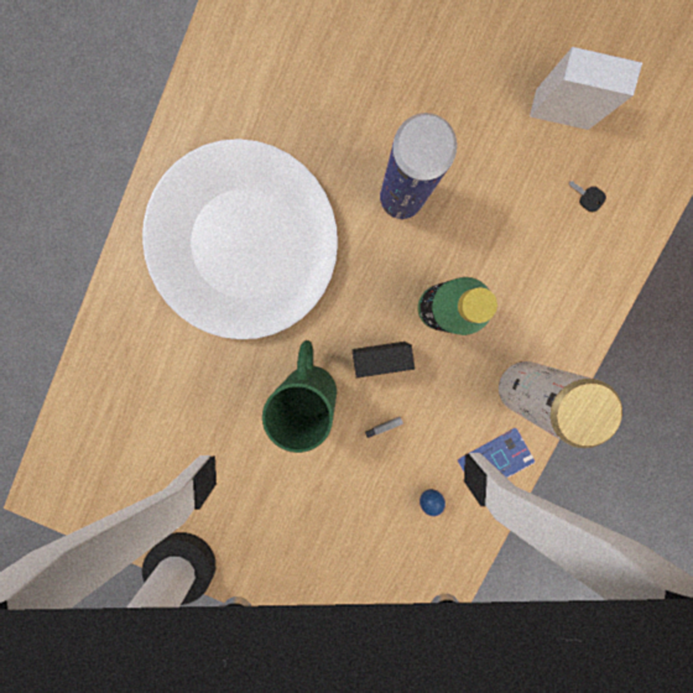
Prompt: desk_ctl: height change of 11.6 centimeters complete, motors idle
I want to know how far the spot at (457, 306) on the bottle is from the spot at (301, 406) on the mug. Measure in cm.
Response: It's about 22.9 centimeters.

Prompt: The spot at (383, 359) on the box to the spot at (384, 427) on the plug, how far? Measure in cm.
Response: About 10 centimeters.

